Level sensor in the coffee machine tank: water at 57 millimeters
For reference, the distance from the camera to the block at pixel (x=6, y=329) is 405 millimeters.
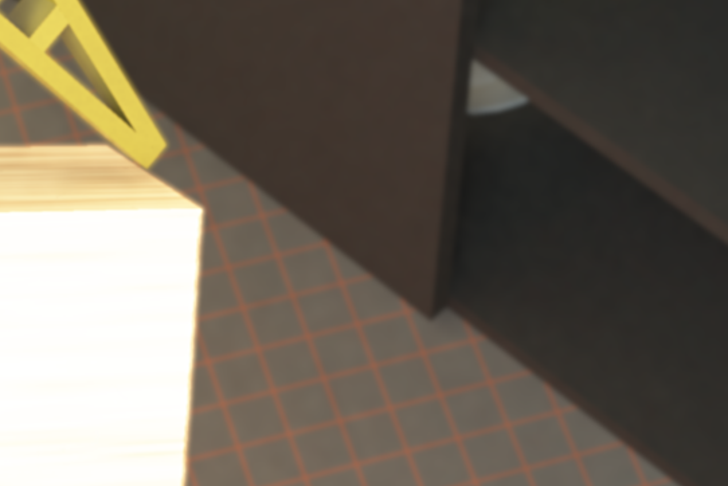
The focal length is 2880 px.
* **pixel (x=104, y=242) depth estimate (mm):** 408
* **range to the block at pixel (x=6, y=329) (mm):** 405
